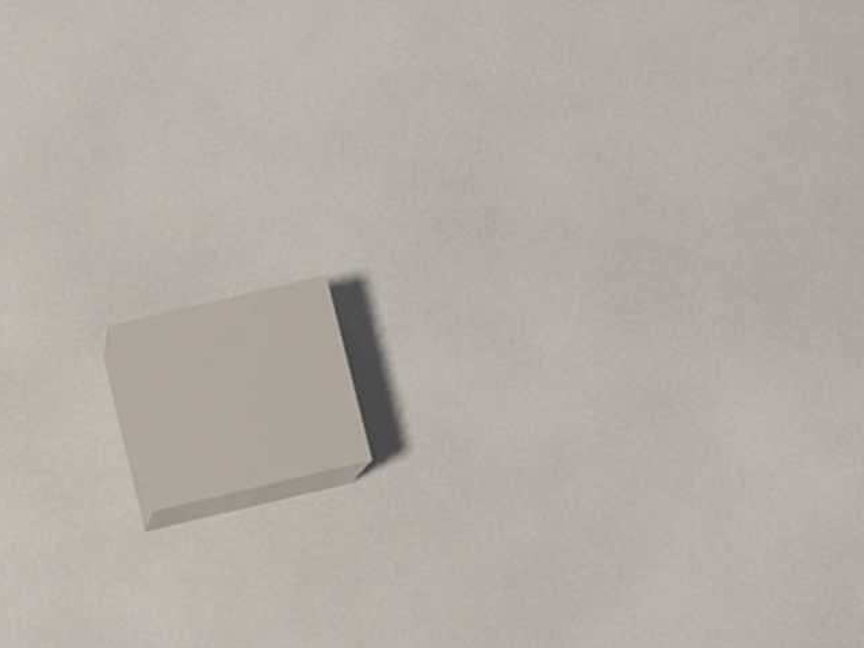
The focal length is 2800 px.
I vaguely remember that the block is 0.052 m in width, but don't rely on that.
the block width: 0.04 m
